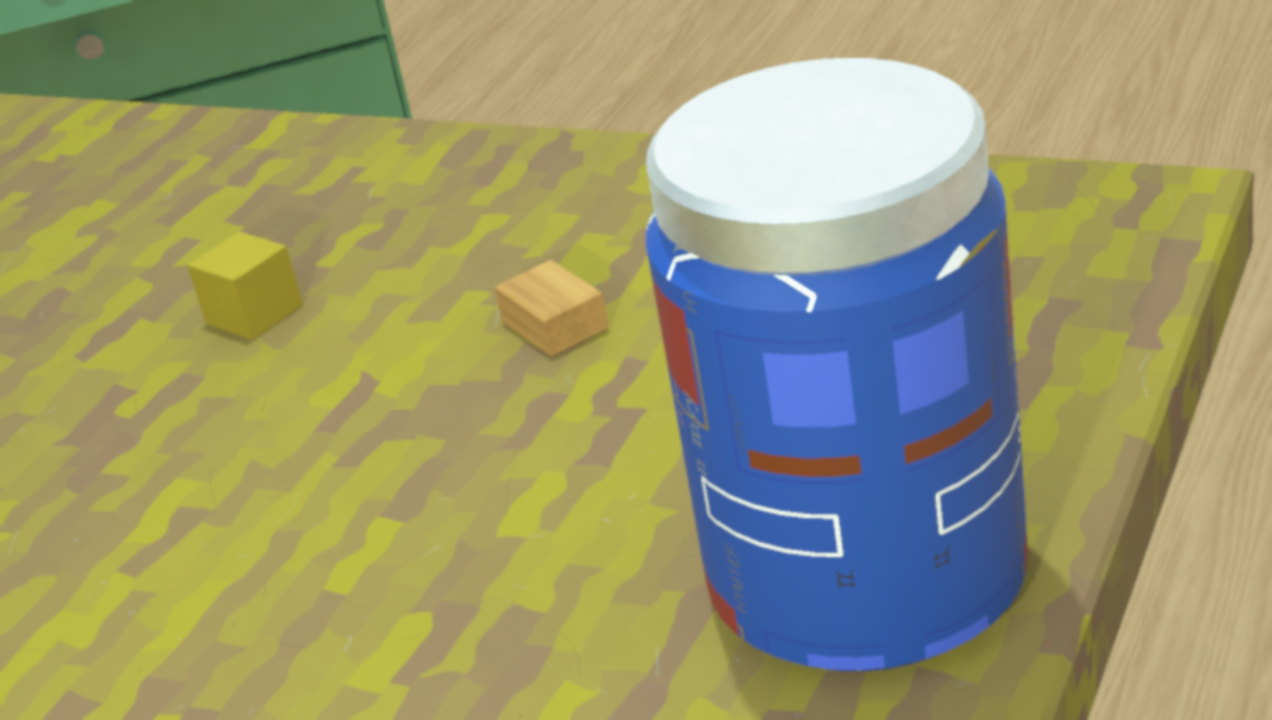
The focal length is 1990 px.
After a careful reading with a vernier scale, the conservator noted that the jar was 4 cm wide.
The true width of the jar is 4 cm.
